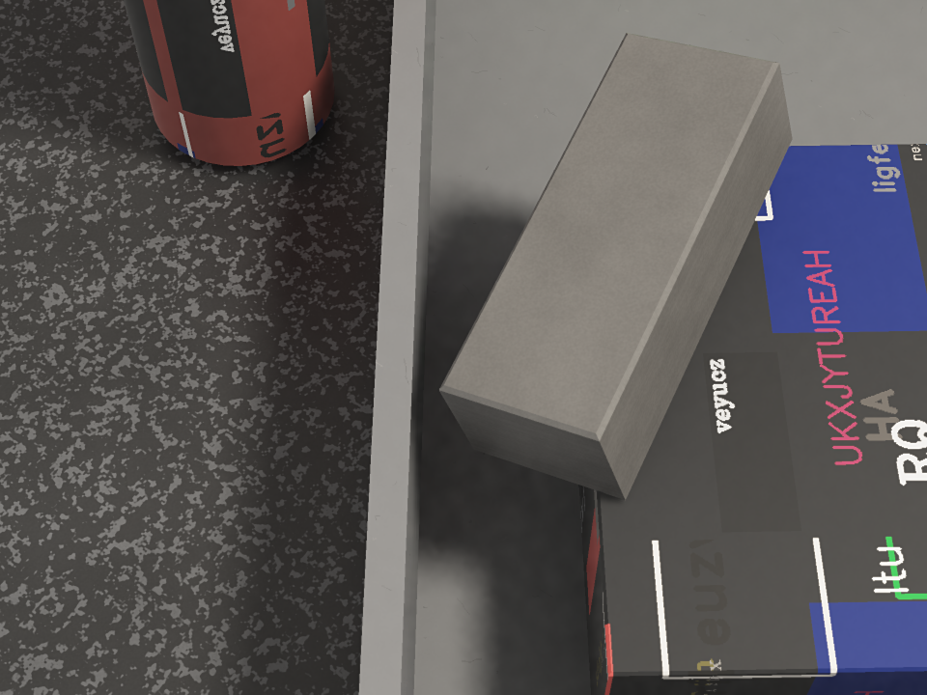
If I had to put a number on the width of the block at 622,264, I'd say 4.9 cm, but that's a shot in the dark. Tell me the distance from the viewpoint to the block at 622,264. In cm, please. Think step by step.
Real size ~ 5.7 cm
Edge pixels: (532, 212), (717, 298)
Apparent size = sqrt((717 - 532)**2 + (298 - 212)**2) = 204 px
Focal length ~ 1630 px
Distance = focal length * real size / apparent size = 1630 * 5.7 / 204 = 45.5 cm
